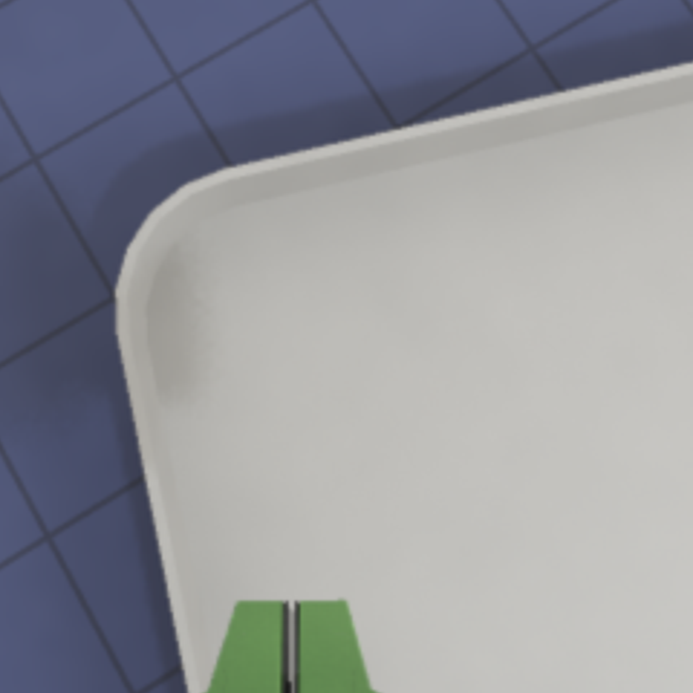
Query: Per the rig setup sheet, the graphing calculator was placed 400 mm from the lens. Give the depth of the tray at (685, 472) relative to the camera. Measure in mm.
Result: 240
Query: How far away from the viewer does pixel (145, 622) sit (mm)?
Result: 237
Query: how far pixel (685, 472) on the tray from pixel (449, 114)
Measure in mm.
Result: 93
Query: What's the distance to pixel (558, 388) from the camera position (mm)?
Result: 241
